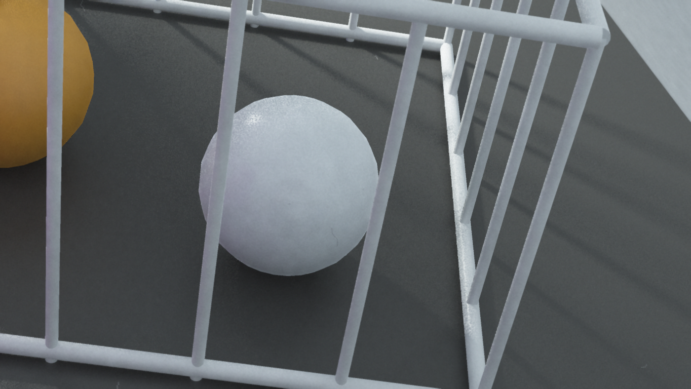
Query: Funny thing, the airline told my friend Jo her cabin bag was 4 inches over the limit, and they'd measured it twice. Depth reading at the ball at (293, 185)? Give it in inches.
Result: Roughly 15.4 inches from the viewpoint.
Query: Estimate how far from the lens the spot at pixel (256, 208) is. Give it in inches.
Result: 15.5 inches, roughly.
